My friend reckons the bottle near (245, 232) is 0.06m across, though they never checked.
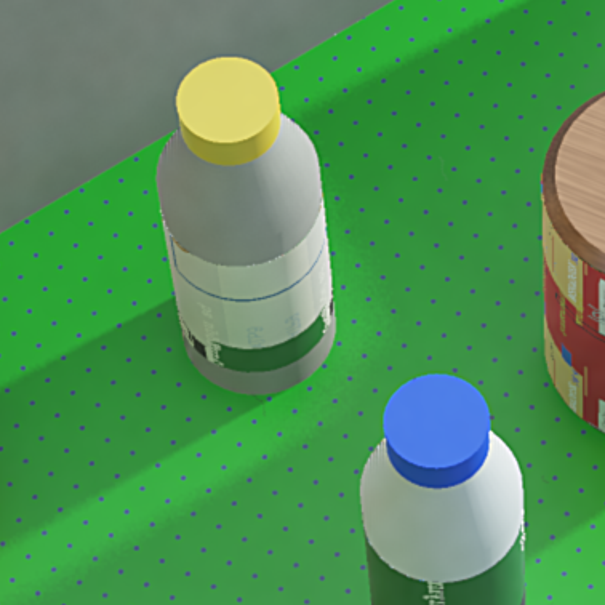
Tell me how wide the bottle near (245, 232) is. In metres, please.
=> The bottle near (245, 232) has a width of 0.05m.
